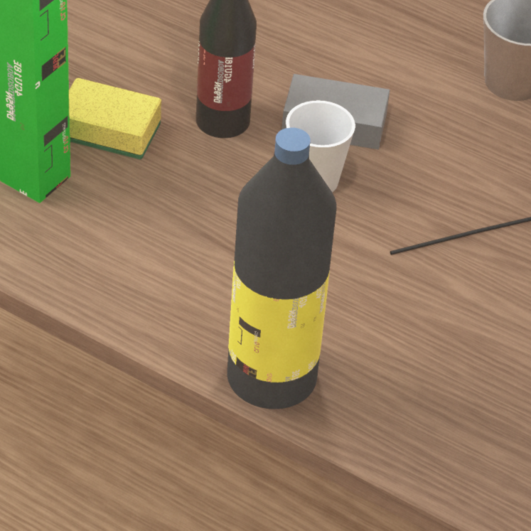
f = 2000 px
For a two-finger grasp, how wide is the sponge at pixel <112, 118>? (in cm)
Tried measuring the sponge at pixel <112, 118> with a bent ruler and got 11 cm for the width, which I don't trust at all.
~10 cm

